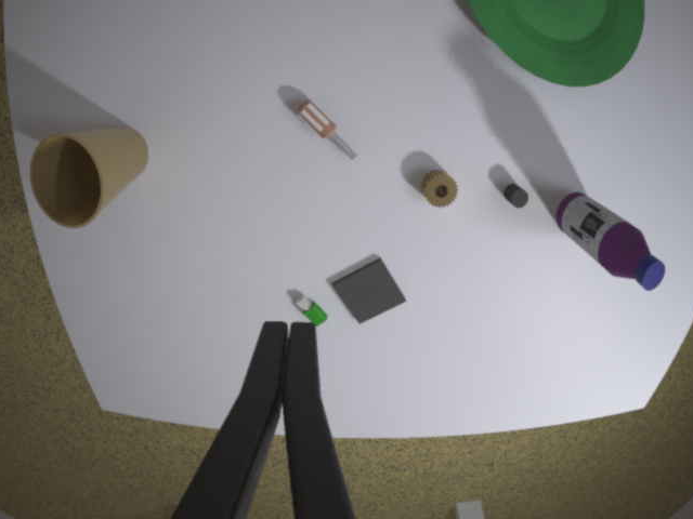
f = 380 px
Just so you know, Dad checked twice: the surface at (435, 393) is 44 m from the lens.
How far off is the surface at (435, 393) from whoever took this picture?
I think there's been a mix-up: it looks like 0.534 m, not 44 m.

